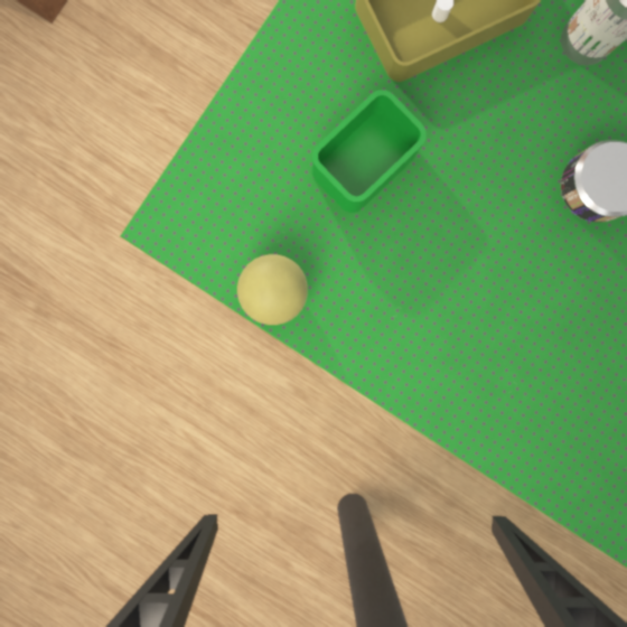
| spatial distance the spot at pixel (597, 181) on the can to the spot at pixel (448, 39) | 23.5 centimetres. |
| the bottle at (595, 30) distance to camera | 45.6 centimetres. |
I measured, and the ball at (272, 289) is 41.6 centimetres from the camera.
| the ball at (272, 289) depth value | 41.6 centimetres. |
